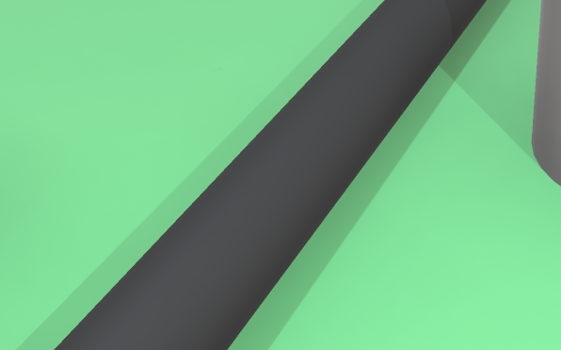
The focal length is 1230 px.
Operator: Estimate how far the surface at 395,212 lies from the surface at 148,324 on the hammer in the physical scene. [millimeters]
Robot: 95 mm
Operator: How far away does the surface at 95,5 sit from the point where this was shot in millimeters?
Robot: 426 mm
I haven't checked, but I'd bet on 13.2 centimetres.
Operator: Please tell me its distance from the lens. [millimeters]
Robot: 426 mm
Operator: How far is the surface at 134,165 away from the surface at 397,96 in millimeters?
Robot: 71 mm
